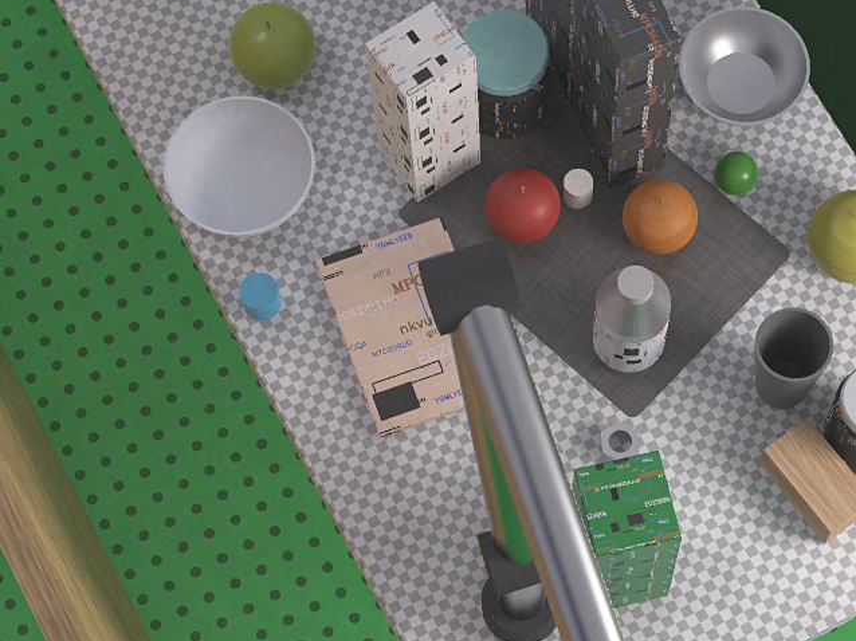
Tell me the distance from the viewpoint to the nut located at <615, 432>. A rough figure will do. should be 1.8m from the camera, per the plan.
That's 2.1m.
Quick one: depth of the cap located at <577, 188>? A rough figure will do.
I'd estimate 2.2m.
